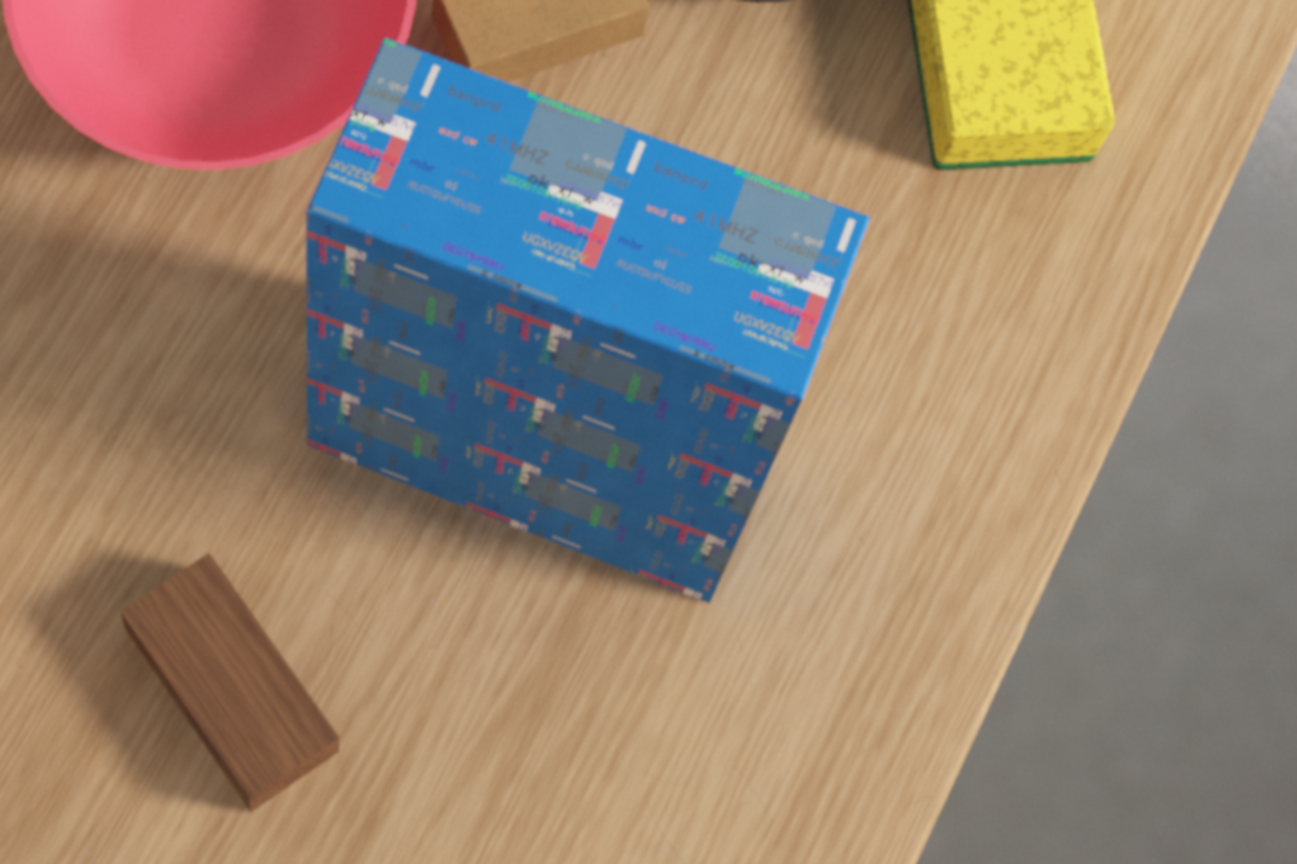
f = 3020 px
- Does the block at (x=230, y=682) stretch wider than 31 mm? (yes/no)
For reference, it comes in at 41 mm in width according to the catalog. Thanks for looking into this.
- yes
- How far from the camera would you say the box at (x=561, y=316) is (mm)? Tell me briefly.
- It's 929 mm away.
